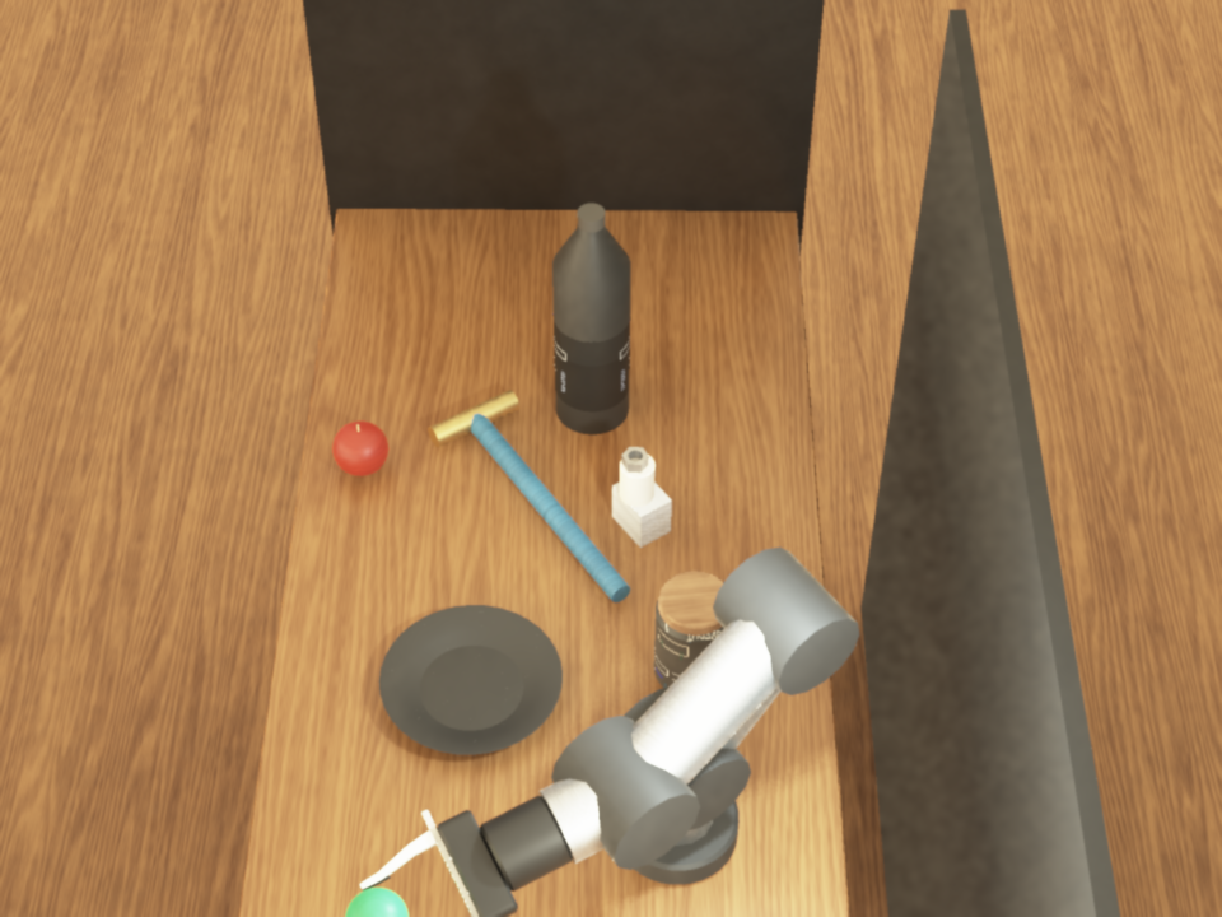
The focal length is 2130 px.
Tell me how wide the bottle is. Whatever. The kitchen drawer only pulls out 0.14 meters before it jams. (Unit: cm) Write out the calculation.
Distance ≈ 239.4 cm
Edge pixels: (554, 319), (629, 319)
Apparent size = 629 - 554 = 75 px
True size = distance × apparent size / focal length = 239.4 × 75 / 2130 = 8.4 cm
